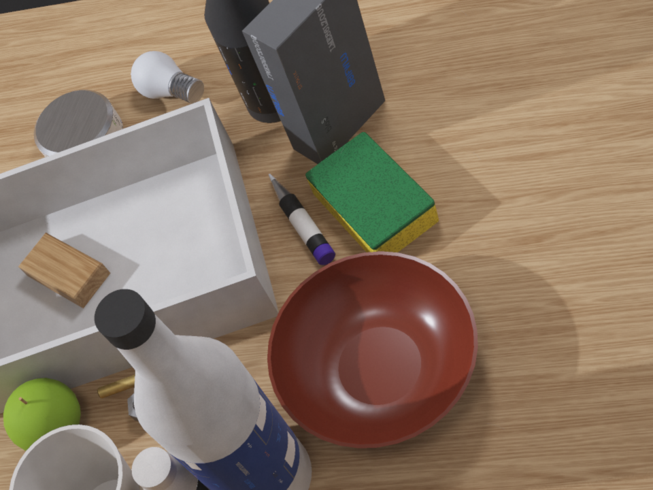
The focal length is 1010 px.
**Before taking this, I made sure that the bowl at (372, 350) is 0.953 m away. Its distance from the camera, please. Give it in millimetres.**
953 mm.

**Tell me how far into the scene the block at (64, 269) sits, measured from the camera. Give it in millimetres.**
Approx. 1051 mm.

